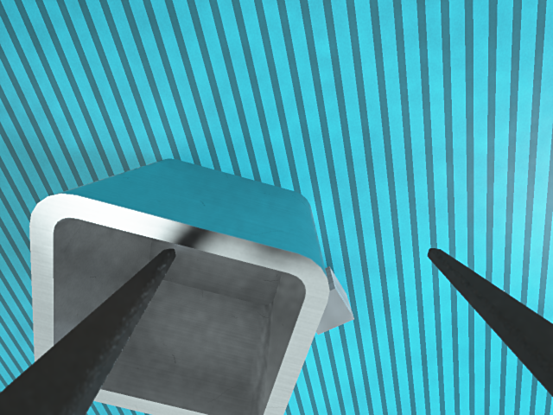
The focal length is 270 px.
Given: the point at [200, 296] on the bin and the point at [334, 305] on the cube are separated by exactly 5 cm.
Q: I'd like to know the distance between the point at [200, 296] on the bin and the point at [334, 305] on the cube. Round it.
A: I get 5 cm.
